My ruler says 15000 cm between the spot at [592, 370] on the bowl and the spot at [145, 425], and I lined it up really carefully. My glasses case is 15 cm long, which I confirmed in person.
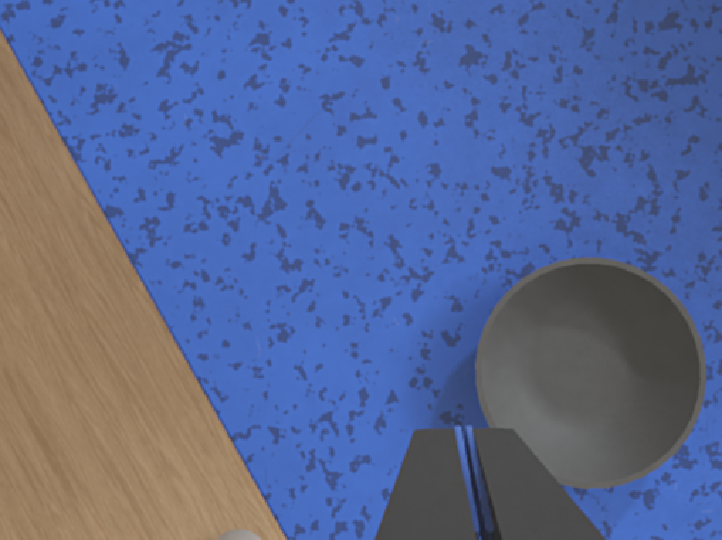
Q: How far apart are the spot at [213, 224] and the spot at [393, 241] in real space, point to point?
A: around 9.7 cm
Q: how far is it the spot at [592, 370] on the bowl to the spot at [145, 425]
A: 15000 cm can't be right. It looks like about 89.1 cm.
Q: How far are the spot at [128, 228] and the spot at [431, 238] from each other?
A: around 16.2 cm
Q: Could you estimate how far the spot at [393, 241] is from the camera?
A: around 37.9 cm
